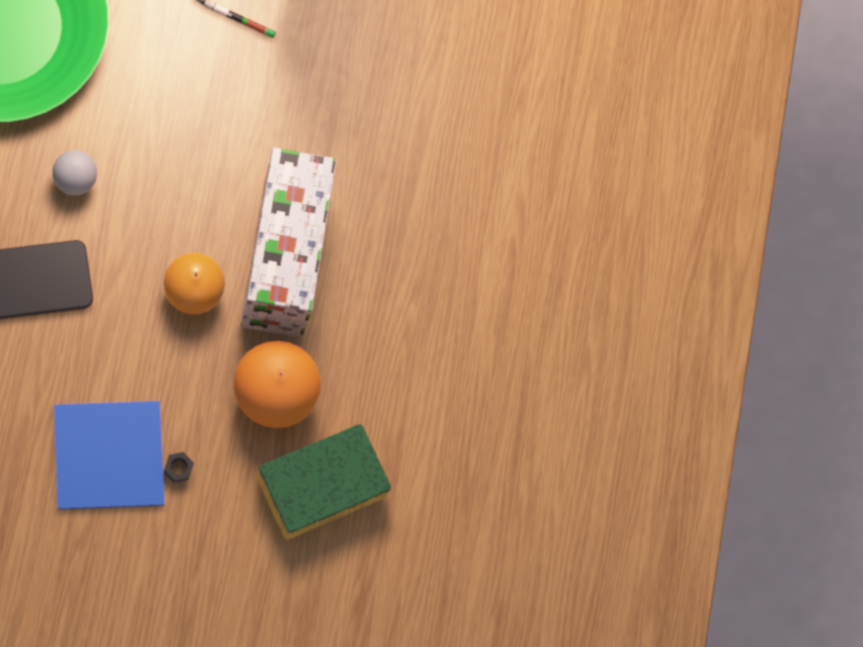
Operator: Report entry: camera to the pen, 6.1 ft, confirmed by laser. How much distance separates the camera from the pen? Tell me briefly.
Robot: 6.1 ft from the camera.
